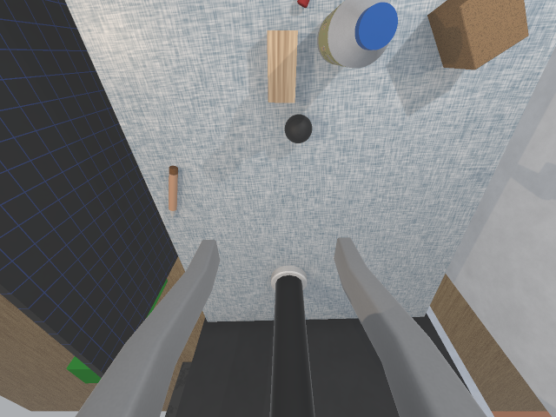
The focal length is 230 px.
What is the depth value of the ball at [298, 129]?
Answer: Roughly 33.6 centimetres.
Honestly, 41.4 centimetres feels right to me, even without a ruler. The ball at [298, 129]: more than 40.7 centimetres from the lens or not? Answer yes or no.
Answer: No.
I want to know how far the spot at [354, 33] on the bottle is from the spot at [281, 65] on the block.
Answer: Roughly 12.7 centimetres.
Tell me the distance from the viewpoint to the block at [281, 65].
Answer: Roughly 30.5 centimetres.
